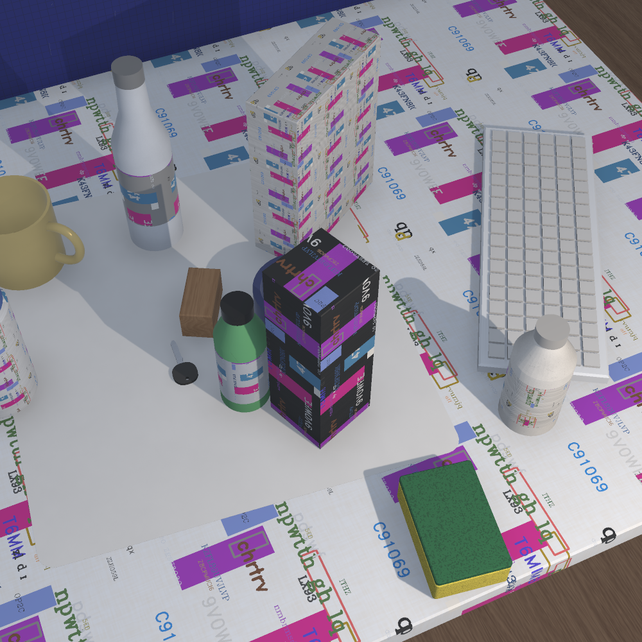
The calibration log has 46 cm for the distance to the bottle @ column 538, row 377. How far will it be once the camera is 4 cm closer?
42 cm
